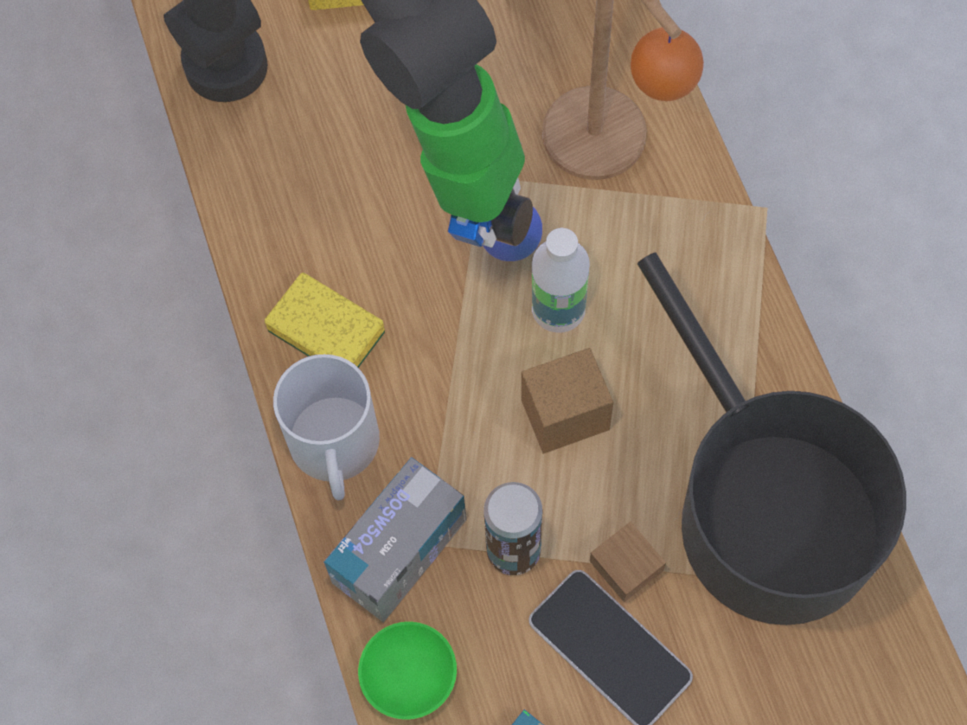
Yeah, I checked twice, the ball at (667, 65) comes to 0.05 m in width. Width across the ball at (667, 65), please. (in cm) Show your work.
Actual span ~ 5.0 cm (given)
Answer: 5.0 cm
